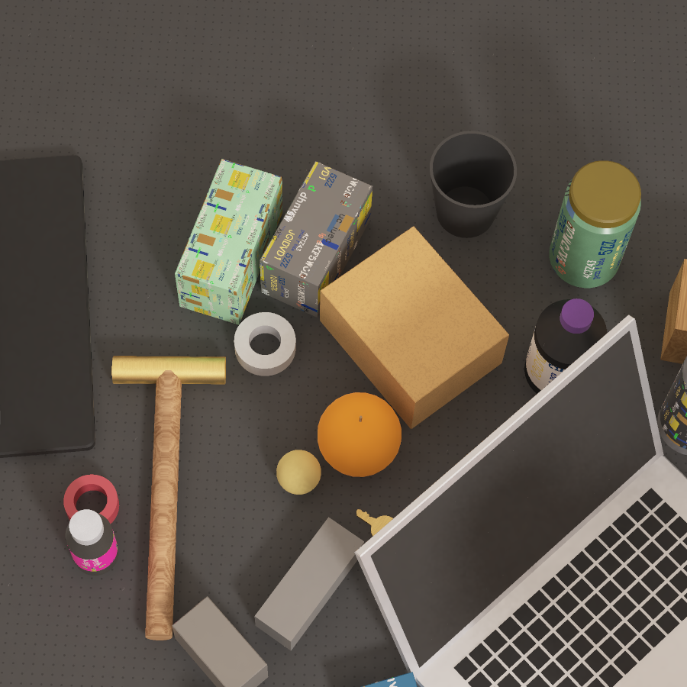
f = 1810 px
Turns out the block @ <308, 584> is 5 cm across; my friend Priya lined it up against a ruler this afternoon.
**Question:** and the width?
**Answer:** 5 cm.

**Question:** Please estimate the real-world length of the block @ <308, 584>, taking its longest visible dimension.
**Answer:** 14 cm.

